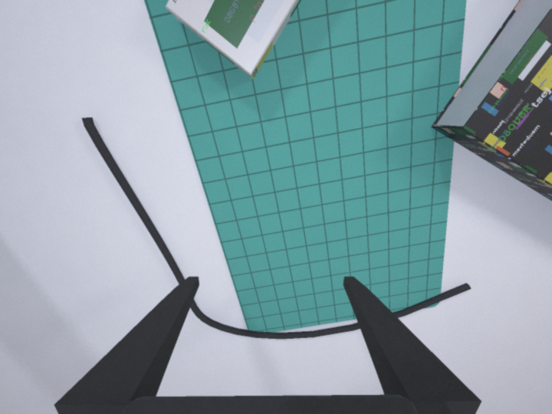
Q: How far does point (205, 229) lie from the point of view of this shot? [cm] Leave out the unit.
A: 21.1
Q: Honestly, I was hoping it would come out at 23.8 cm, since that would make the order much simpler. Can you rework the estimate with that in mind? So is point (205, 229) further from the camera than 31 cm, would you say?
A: No.
